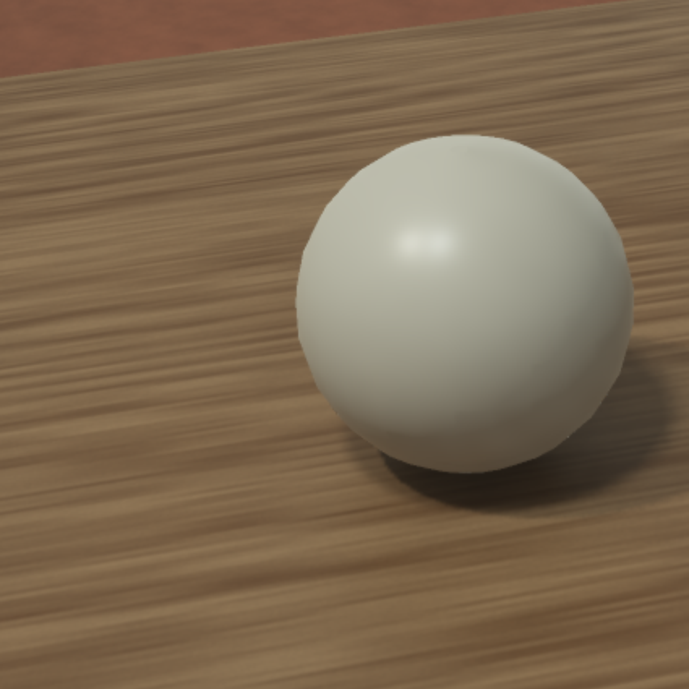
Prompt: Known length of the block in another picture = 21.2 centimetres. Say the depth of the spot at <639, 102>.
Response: ~39.9 centimetres

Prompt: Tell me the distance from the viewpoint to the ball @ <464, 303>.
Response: ~25.9 centimetres

